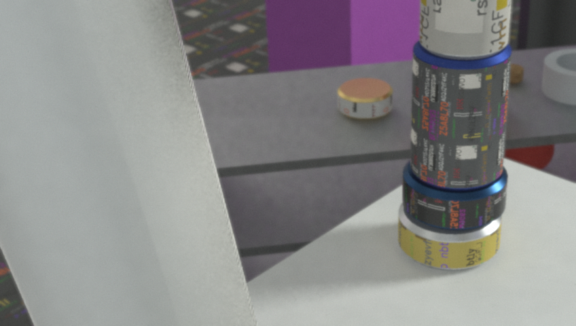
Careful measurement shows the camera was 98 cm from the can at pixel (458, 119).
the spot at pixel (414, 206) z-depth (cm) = 105.5
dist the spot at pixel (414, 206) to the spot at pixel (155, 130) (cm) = 69.8
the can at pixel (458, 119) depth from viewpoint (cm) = 98
